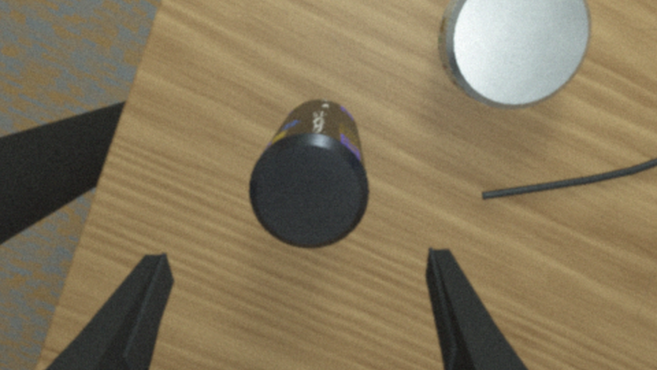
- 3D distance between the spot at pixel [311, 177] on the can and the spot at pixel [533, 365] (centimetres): 28.5
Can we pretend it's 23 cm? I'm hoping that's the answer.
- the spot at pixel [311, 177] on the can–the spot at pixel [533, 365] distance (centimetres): 28.5
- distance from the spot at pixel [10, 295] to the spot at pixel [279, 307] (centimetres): 103
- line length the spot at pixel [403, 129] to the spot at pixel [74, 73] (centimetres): 87.7
